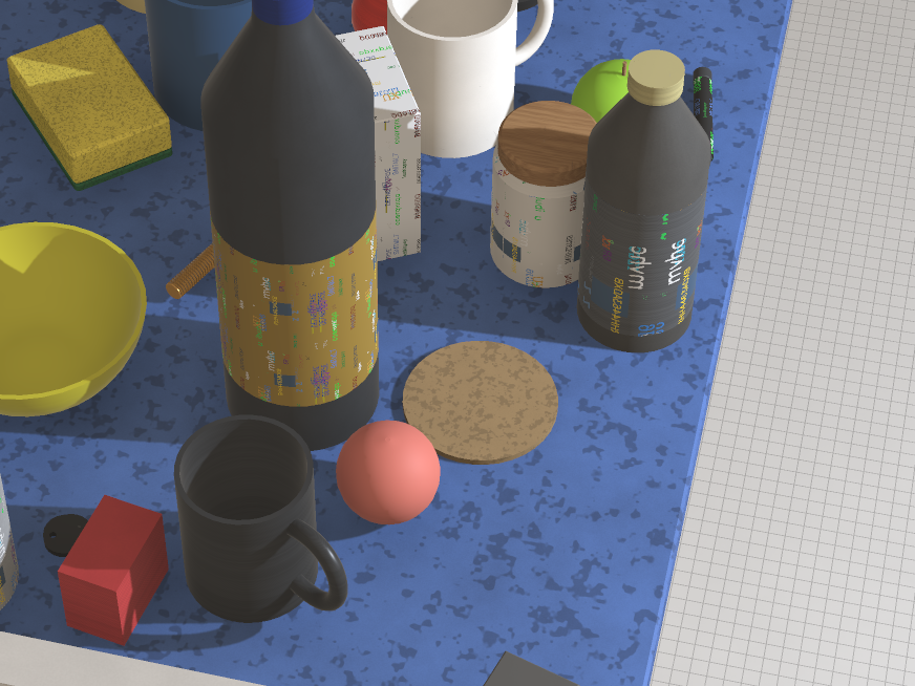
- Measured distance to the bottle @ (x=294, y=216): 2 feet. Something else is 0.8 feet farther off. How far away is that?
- 2.8 feet
